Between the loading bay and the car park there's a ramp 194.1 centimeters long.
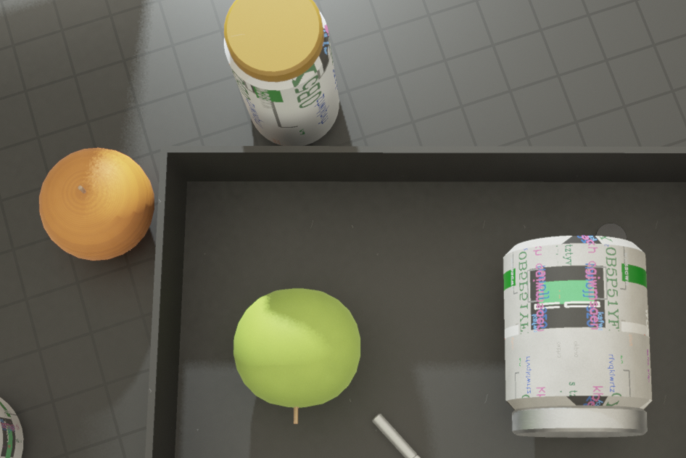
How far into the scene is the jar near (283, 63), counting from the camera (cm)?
69 centimeters
